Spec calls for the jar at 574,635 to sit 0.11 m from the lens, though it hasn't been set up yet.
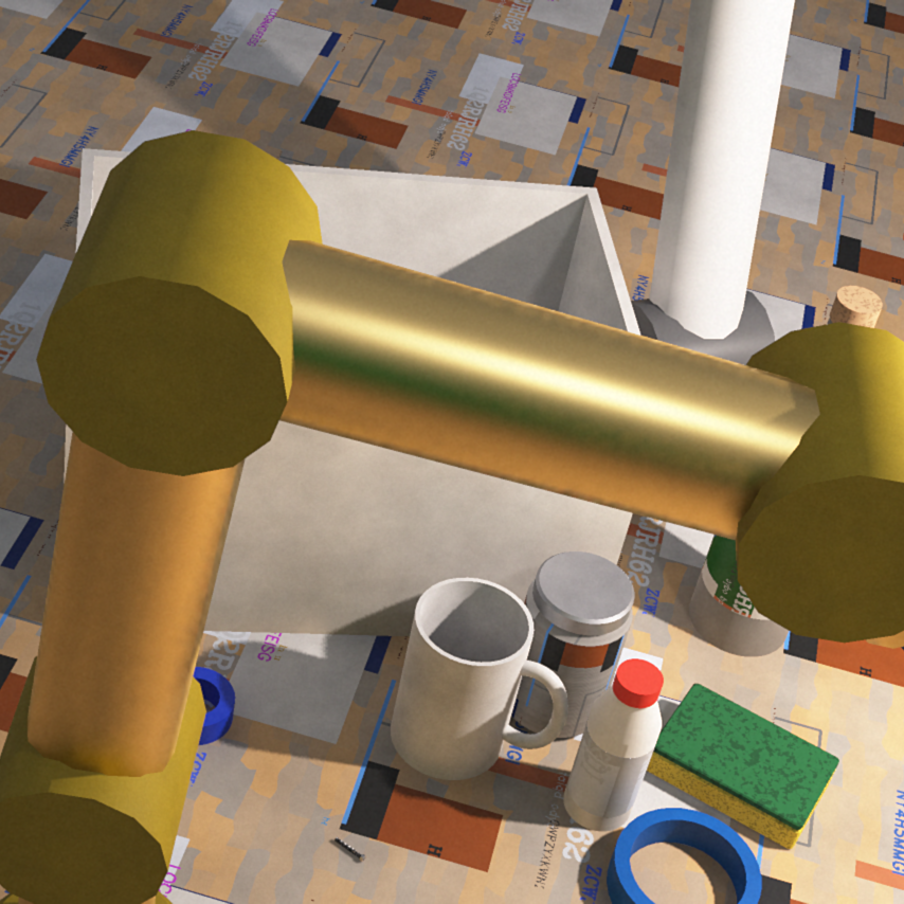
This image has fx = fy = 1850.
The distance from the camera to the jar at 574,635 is 1.21 m.
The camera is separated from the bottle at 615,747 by 1.17 m.
